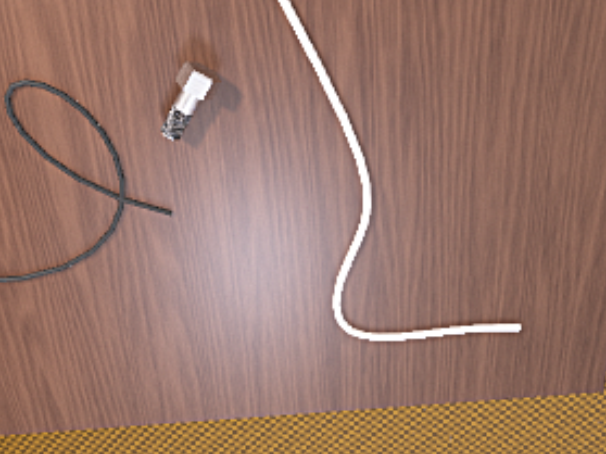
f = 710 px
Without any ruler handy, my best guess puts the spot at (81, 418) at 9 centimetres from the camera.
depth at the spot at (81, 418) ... 48 centimetres
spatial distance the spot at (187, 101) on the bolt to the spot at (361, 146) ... 10 centimetres
